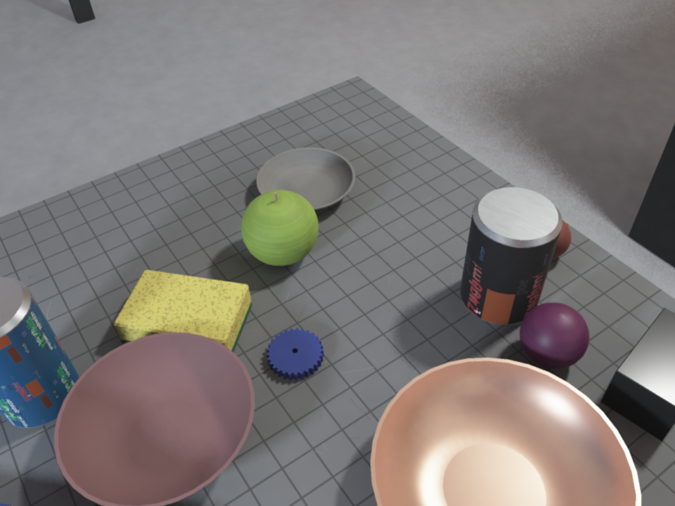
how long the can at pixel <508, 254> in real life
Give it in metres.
0.124
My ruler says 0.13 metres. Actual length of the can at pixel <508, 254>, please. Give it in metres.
0.13
